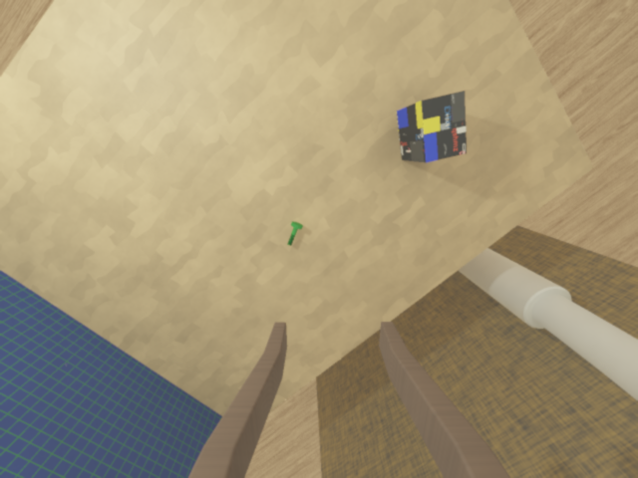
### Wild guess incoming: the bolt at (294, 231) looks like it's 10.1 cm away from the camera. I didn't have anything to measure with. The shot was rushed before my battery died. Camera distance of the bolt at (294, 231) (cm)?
41.6 cm

